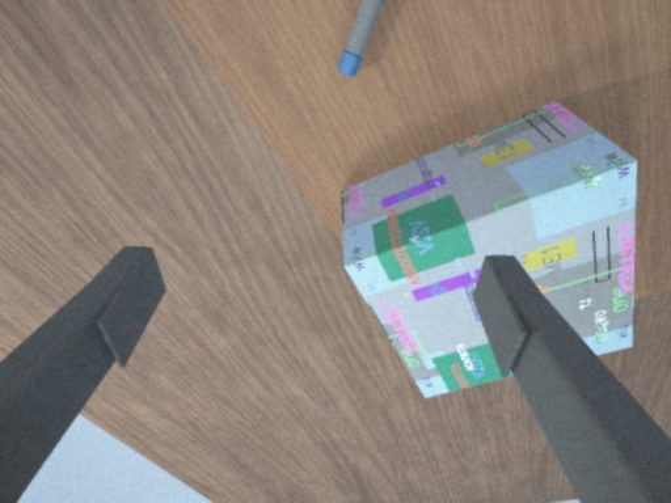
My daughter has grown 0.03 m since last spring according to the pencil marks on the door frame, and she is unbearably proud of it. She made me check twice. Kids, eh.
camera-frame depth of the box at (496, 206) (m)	0.2
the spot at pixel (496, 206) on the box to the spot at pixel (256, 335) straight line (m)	0.27
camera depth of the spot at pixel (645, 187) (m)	0.28
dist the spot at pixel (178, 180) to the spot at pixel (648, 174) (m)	0.33
